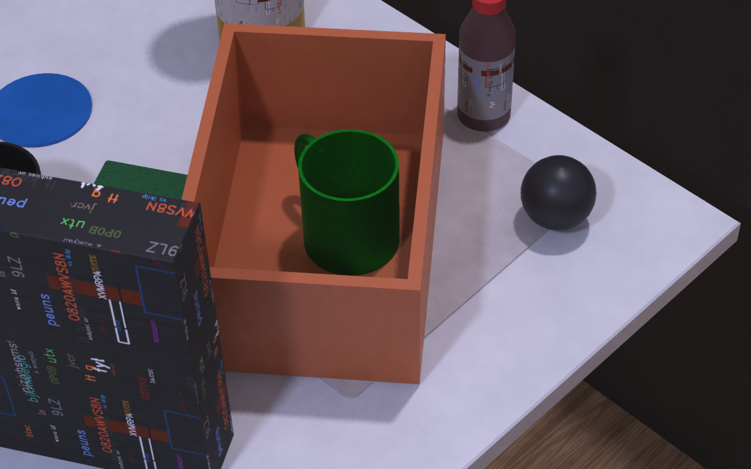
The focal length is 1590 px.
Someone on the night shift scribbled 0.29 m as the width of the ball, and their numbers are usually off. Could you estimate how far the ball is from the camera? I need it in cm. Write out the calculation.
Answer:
True span ≈ 6.6 cm
Endpoints: (531, 219), (585, 166)
Span in the image = √((585 − 531)² + (219 − 166)²) = 76 px
Distance from the camera = focal length × true span ÷ span in the image = 1590 × 6.6 ÷ 76 = 138.1 cm
